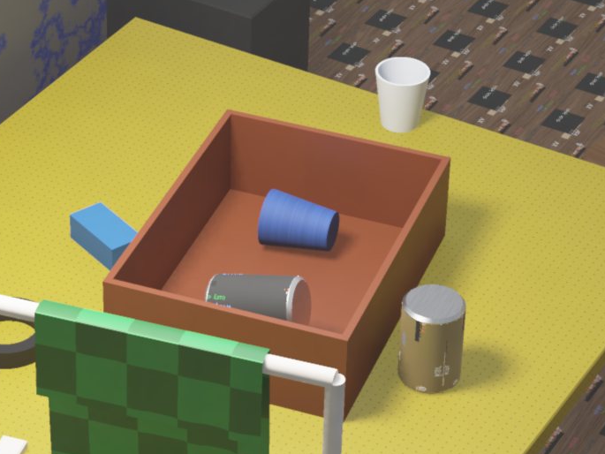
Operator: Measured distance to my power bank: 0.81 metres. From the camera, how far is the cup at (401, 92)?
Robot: 3.23 metres
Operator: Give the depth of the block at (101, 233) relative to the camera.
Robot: 3 metres
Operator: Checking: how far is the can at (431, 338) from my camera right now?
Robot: 2.77 metres
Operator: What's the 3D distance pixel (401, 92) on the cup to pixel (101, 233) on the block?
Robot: 0.48 metres
